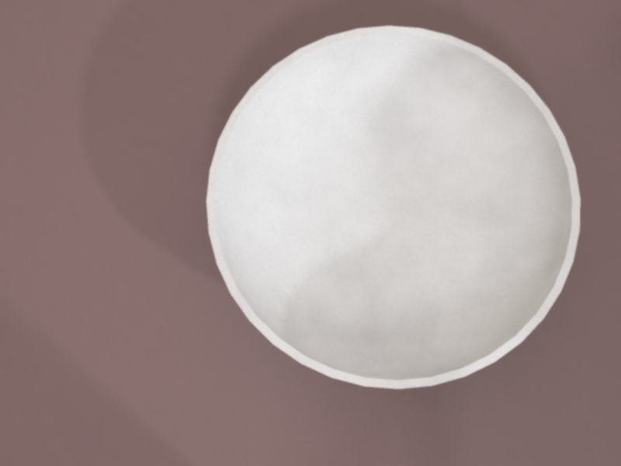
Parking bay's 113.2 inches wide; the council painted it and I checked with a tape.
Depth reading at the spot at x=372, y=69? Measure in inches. Estimated at 15 inches.
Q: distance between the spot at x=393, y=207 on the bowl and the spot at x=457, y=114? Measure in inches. Roughly 1.8 inches.
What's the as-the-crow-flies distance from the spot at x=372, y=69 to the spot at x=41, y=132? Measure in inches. Estimated: 5.5 inches.
